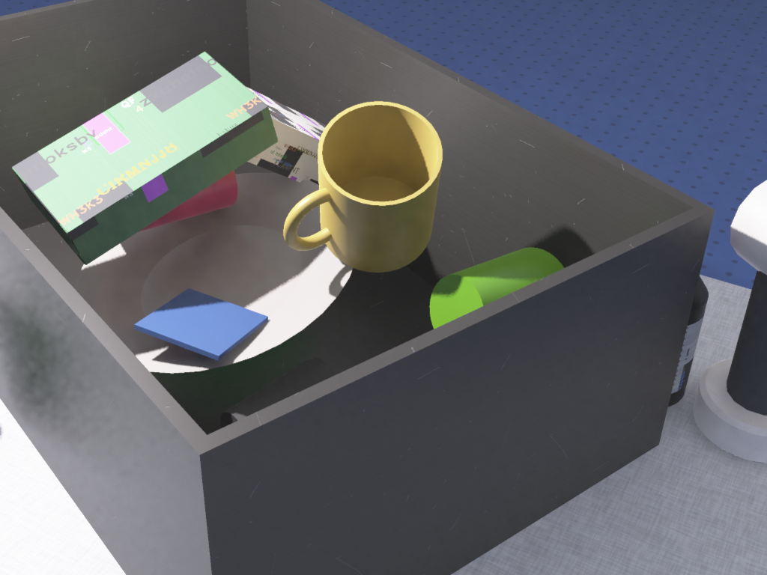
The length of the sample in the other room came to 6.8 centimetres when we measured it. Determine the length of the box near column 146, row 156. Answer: My estimate is 17.6 centimetres.
